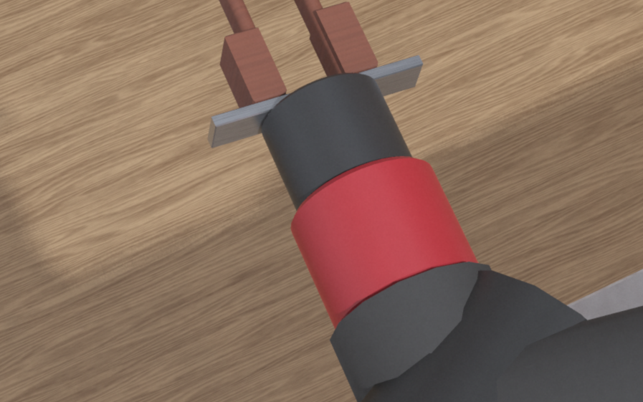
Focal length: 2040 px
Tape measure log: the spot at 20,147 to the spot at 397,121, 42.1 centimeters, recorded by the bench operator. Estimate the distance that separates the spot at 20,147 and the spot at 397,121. 42.1 centimeters
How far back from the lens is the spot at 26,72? about 231.9 centimeters
